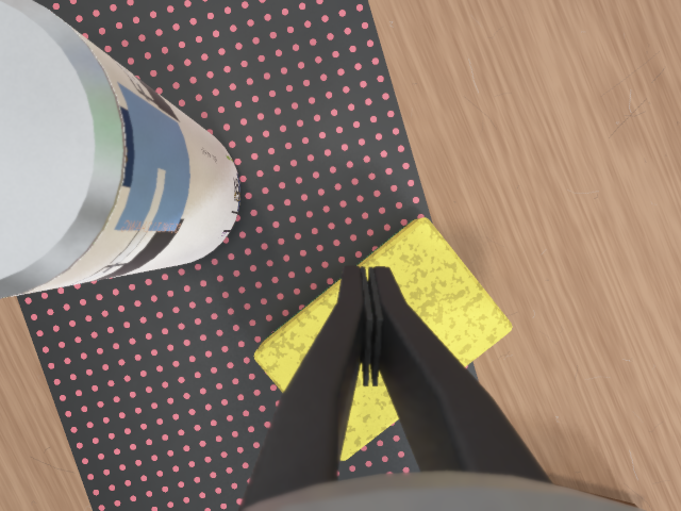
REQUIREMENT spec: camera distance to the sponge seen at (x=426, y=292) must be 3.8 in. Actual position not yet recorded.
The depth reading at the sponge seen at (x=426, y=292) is 6.7 in.
